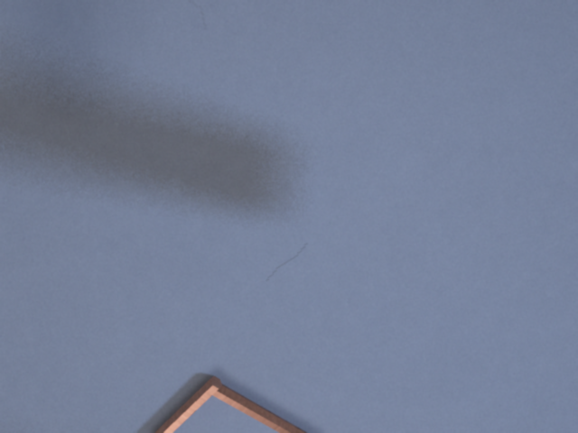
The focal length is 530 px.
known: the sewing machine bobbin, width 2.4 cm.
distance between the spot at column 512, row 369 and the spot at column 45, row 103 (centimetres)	13.8
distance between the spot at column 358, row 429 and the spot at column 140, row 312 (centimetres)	7.5
